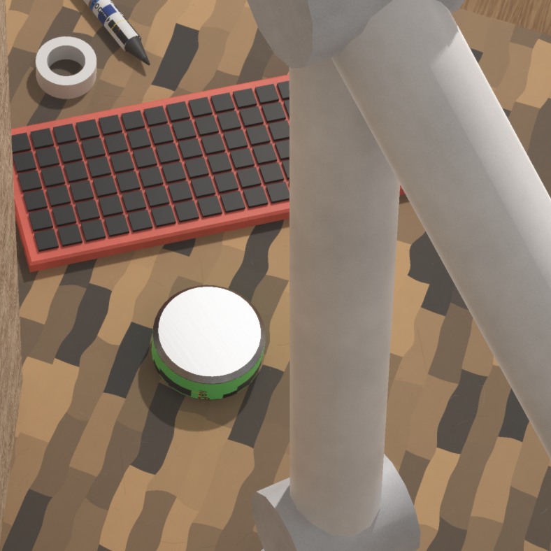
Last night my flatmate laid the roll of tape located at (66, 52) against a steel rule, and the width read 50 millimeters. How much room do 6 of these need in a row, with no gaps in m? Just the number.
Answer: 0.3
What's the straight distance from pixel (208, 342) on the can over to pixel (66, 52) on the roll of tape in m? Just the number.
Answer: 0.31
